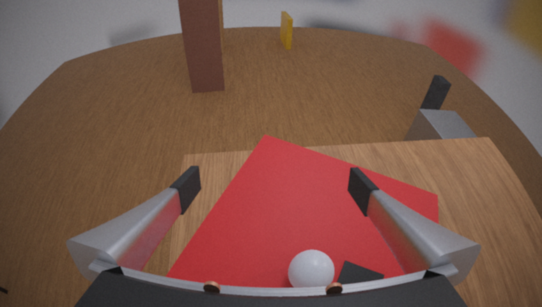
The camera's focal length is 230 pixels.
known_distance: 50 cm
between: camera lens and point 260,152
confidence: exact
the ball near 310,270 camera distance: 27 cm
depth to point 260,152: 50 cm
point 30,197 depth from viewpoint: 140 cm
